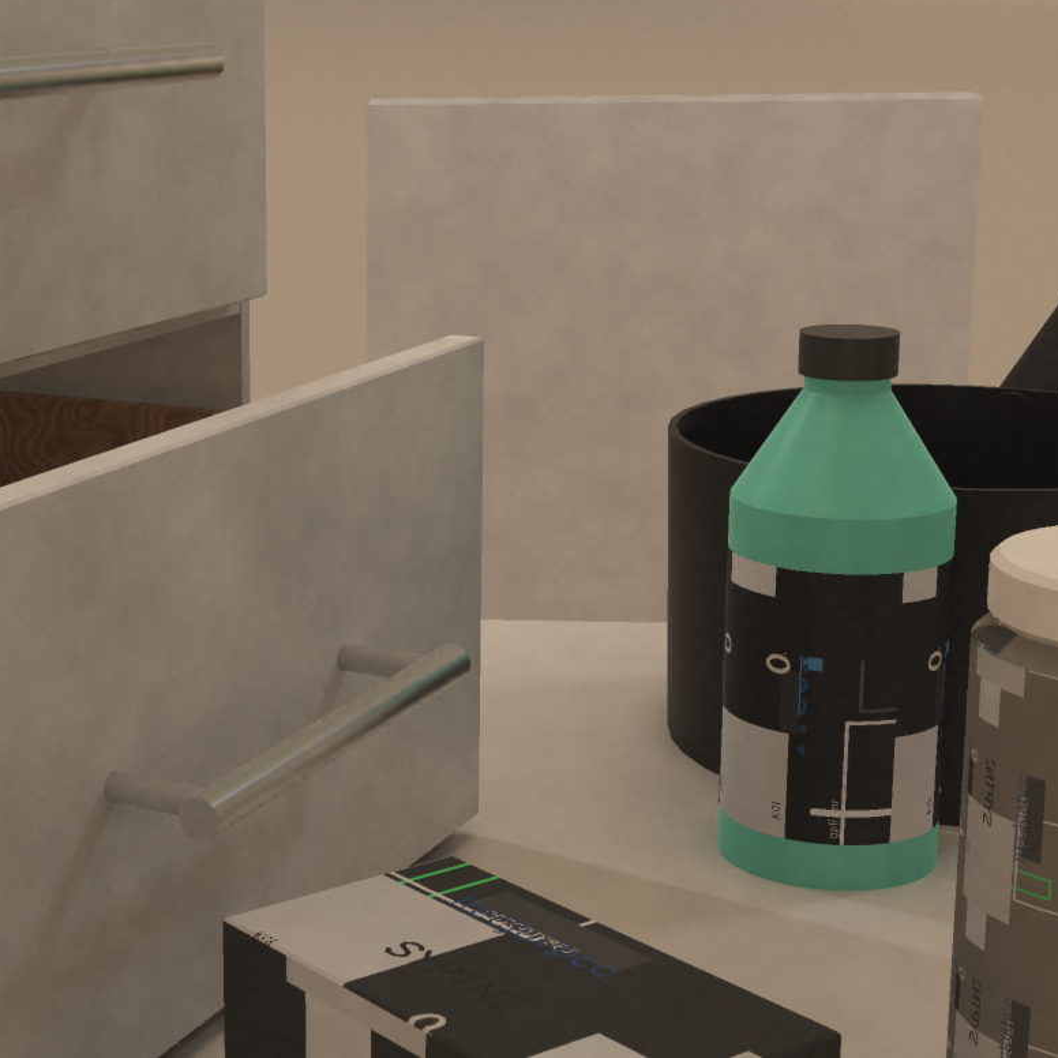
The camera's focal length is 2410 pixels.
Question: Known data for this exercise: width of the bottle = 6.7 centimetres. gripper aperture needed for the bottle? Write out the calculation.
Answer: Real size = 6.7 cm (given)
No estimate is needed, so the answer is 6.7 cm.
